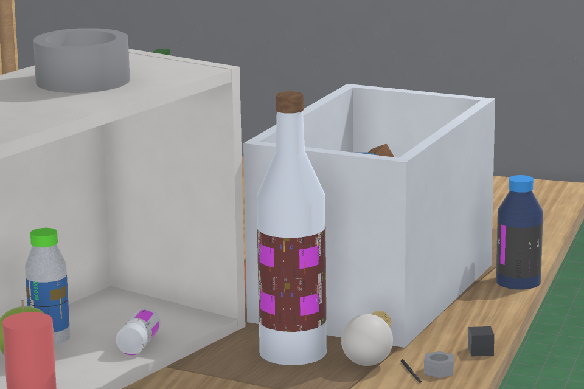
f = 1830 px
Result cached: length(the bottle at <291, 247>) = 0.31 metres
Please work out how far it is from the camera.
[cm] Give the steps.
Physical span ≈ 31.0 cm (given)
Opposite edges: (289, 91), (293, 364)
Apparent span = sqrt((293 - 289)^2 + (364 - 91)^2) = 273 px
Distance = focal length * physical span / apparent span = 1830 * 31.0 / 273 = 207.8 cm
